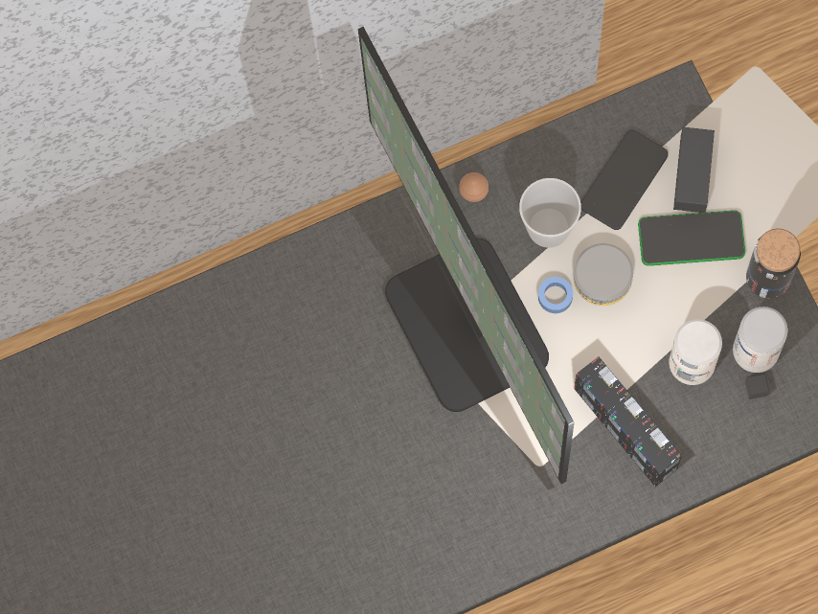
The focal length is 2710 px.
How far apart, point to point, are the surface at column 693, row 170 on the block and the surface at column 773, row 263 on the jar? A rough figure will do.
22 centimetres
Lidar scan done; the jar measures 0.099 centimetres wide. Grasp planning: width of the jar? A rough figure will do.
It looks closer to 6 centimetres, so I'd double-check that 0.099 centimetres.
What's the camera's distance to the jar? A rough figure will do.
374 centimetres
